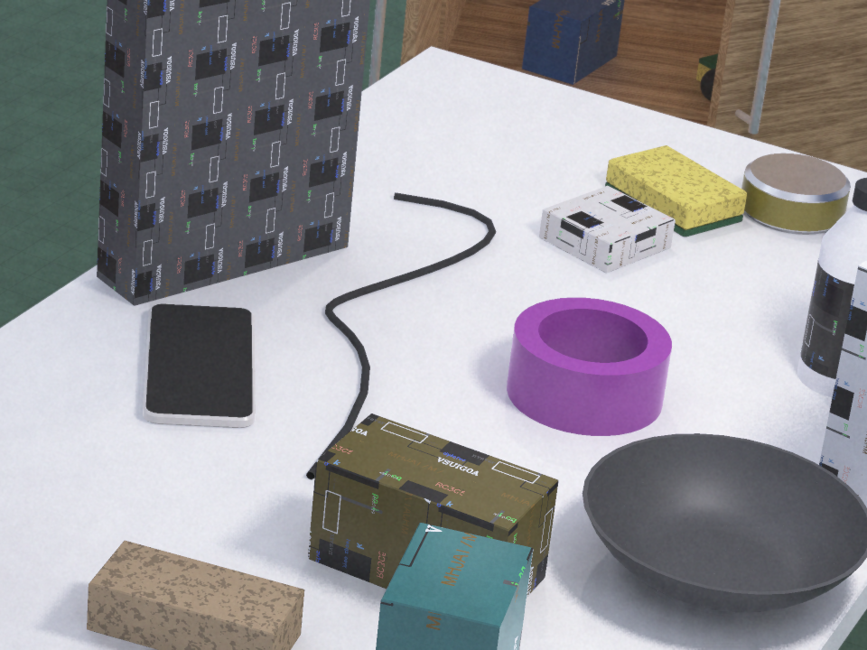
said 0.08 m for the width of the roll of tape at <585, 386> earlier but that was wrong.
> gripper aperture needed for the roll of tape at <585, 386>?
About 0.11 m
